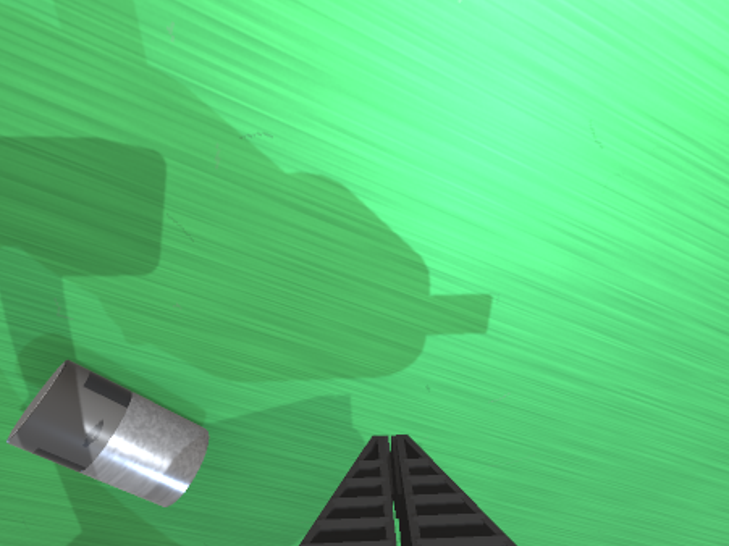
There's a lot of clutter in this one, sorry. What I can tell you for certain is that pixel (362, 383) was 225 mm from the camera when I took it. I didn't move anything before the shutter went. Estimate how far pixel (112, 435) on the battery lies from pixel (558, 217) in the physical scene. It comes to 195 mm.
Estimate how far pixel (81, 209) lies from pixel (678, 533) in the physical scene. It comes to 393 mm.
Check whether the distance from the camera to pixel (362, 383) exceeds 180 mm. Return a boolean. true
